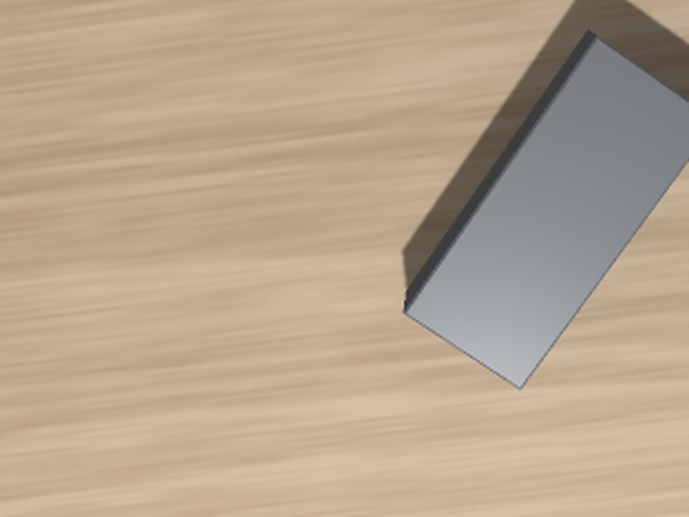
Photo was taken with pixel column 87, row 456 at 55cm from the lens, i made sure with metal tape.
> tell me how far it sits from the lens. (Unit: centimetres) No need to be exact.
It's 55cm away.
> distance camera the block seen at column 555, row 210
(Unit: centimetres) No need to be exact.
It's 48cm away.
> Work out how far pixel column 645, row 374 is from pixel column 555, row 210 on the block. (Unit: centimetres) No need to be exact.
I get 9cm.
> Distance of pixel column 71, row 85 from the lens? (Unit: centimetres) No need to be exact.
Depth: 52cm.
